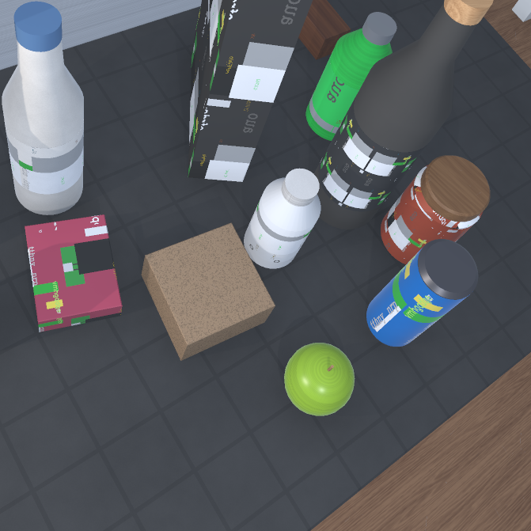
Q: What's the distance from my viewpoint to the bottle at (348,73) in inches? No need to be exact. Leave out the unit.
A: 27
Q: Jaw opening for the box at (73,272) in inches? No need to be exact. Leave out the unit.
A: 3
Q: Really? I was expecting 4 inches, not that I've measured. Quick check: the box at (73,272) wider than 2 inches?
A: Yes
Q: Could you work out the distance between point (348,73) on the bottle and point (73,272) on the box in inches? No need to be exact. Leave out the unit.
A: 12
